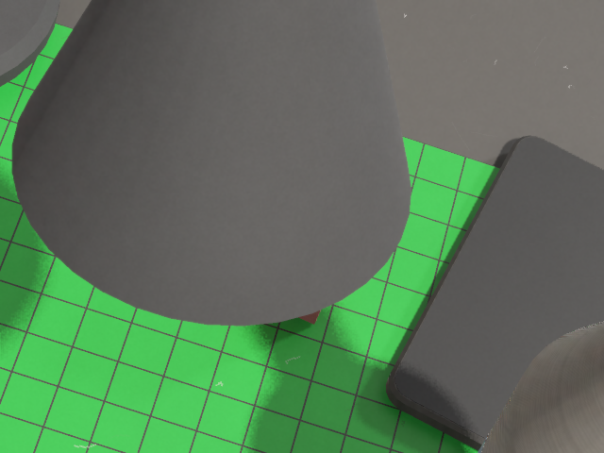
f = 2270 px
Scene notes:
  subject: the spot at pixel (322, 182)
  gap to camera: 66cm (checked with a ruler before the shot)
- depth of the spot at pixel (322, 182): 66cm.
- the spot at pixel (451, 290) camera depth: 110.5cm.
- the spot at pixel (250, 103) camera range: 63.7cm.
